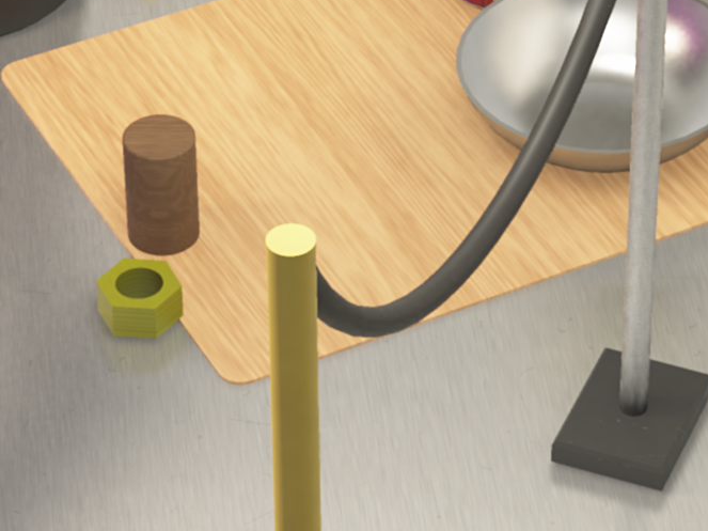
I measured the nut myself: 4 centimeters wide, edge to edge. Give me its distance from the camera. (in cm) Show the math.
Actual span ~ 4.0 cm (your figure)
Edges: (97, 298), (182, 298)
Apparent span = 182 - 97 = 85 px
Focal length ~ 3910 px
Distance from the camera = focal length * actual span / apparent span = 3910 * 4.0 / 85 = 184.0 cm
